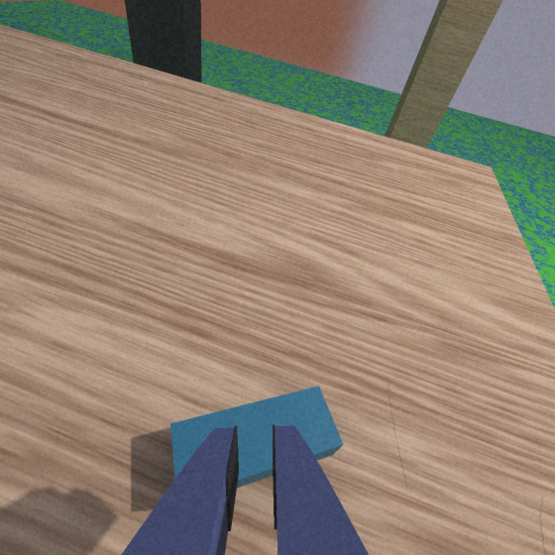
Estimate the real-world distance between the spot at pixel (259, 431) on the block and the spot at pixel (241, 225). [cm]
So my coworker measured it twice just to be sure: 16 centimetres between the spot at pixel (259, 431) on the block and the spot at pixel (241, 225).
16 centimeters
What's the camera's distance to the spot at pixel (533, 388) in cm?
18.5 centimeters
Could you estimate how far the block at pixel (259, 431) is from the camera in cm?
12.7 centimeters
